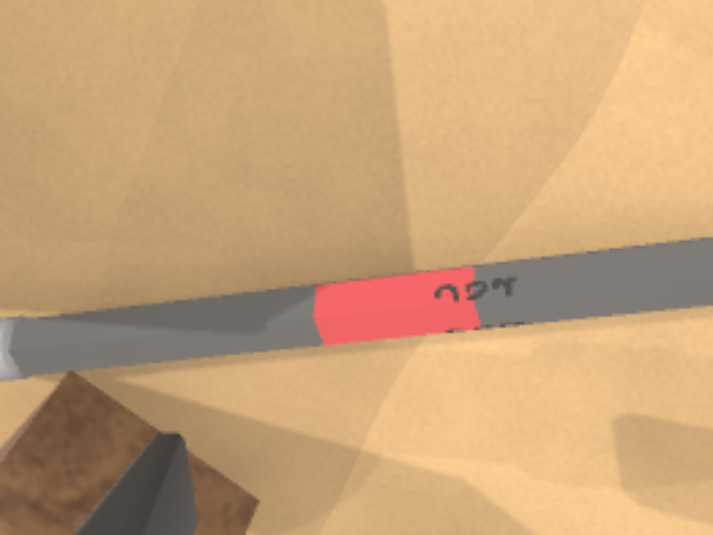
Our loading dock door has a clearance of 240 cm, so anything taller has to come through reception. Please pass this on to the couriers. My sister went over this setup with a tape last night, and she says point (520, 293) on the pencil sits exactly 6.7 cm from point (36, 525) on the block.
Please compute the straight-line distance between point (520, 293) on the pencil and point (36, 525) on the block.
6.7 cm
